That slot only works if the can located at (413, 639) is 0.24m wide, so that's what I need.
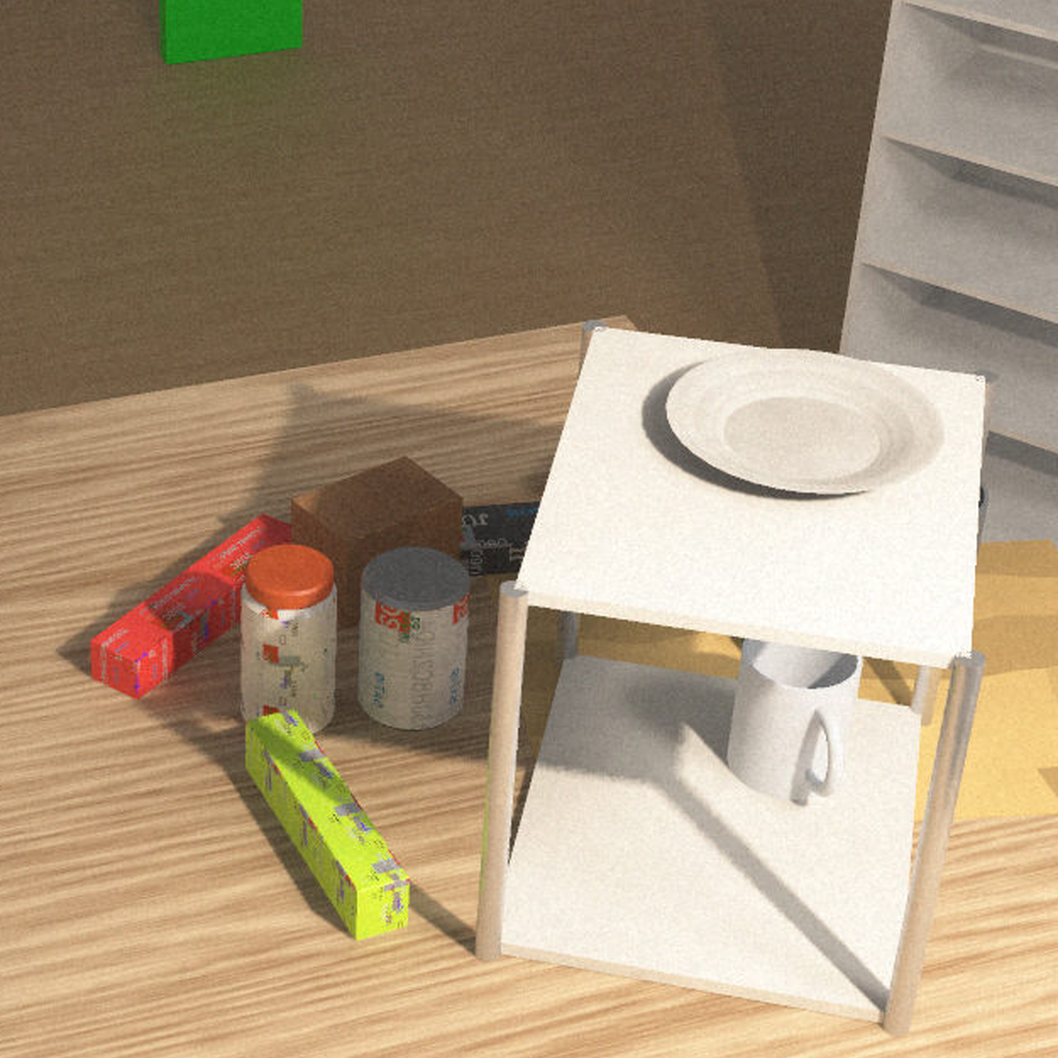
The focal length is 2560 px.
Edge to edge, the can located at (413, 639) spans 0.07m.
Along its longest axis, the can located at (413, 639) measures 0.13m.
